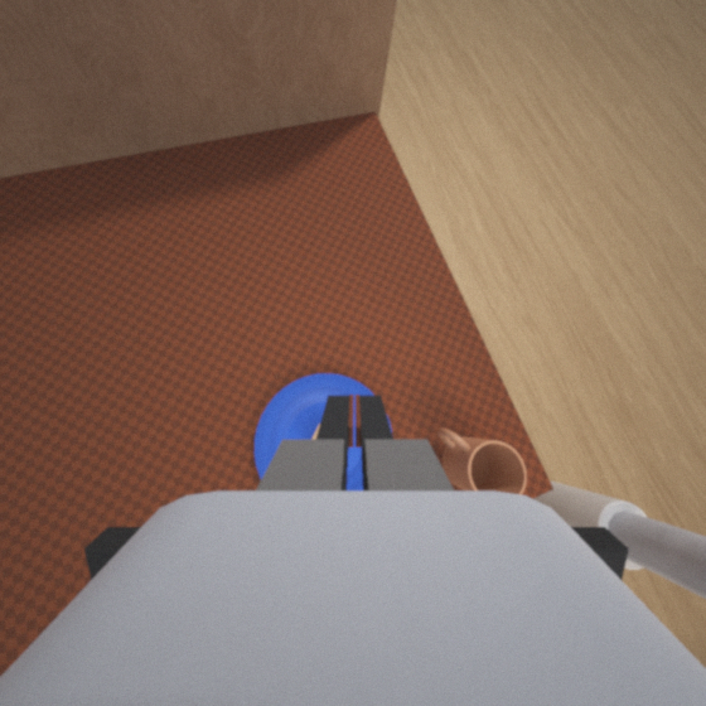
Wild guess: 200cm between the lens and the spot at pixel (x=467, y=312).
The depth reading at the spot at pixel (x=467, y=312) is 48.4cm.
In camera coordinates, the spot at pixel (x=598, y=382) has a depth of 124.8cm.
